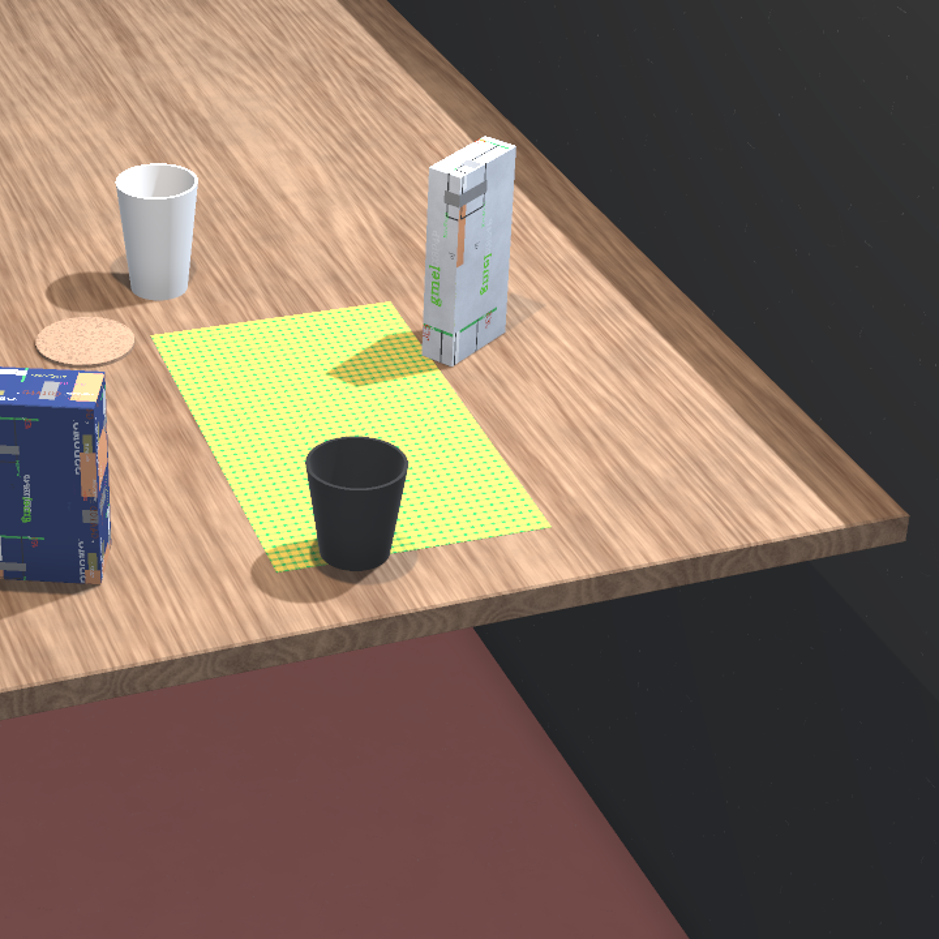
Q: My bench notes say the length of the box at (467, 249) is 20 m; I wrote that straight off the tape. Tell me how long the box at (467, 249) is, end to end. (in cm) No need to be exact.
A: Roughly 20 cm. The 20 m figure must have the wrong number or unit.
